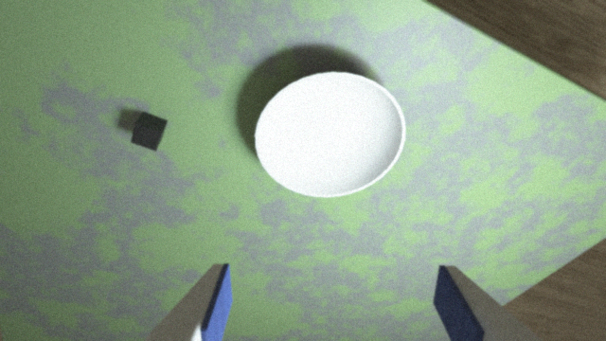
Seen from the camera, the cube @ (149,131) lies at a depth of 43.1 cm.
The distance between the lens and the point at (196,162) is 50.2 cm.
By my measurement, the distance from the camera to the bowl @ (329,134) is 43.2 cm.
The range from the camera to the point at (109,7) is 33.7 cm.
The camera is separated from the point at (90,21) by 34.4 cm.
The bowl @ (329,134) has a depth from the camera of 43.2 cm.
